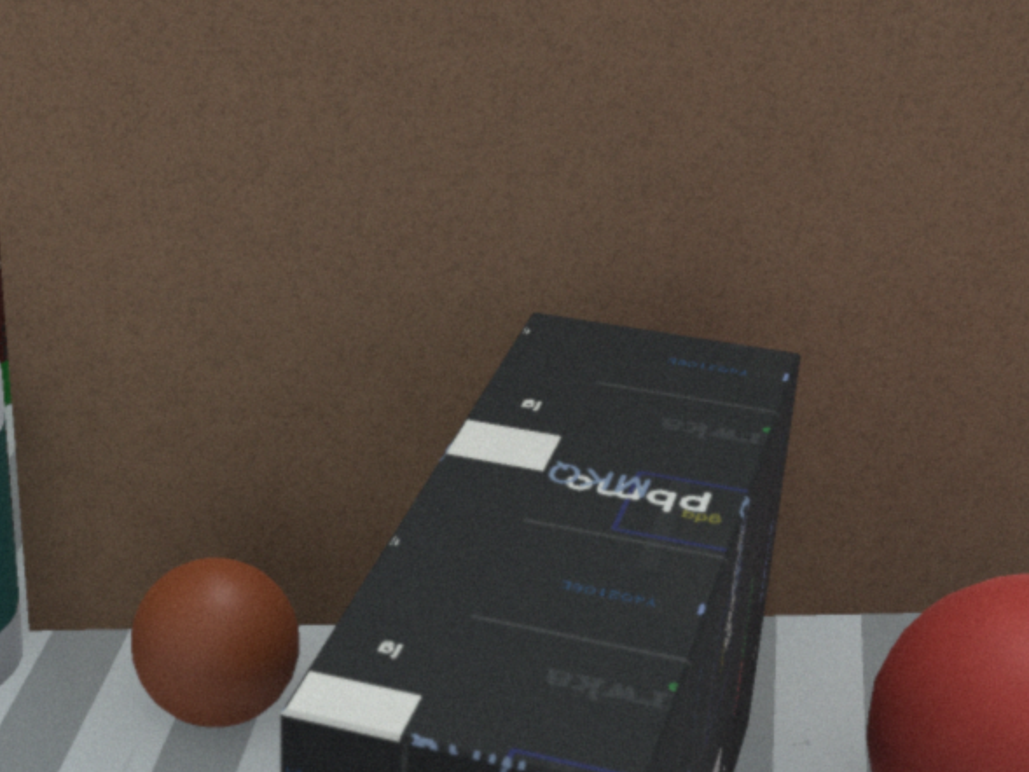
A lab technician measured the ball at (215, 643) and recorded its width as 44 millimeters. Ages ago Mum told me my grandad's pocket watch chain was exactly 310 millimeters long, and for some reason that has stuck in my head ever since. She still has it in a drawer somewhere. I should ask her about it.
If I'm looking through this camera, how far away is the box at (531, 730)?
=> 367 millimeters
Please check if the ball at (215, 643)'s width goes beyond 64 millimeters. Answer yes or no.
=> no
